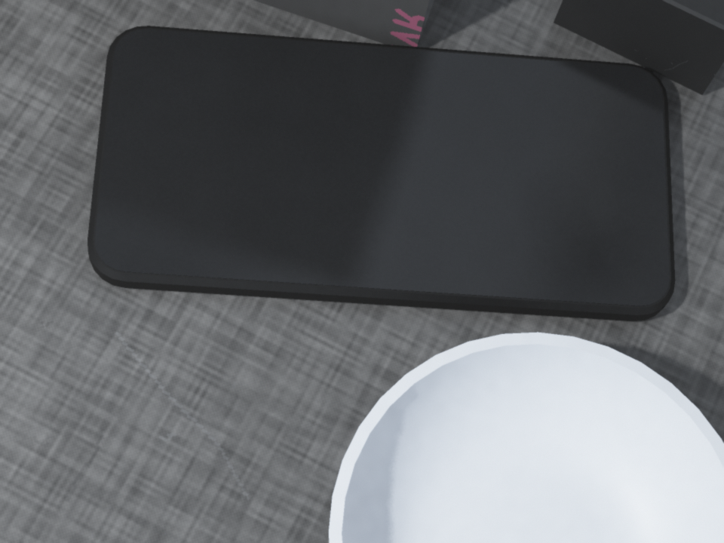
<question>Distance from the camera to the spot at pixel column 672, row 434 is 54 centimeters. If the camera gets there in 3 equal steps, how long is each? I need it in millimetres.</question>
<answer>180 mm</answer>
